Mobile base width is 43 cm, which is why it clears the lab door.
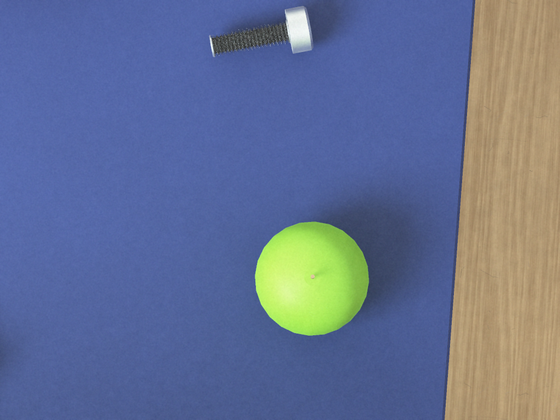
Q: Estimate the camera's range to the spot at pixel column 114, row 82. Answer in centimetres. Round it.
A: ~102 cm
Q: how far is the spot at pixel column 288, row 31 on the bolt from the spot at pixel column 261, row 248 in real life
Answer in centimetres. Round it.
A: ~15 cm
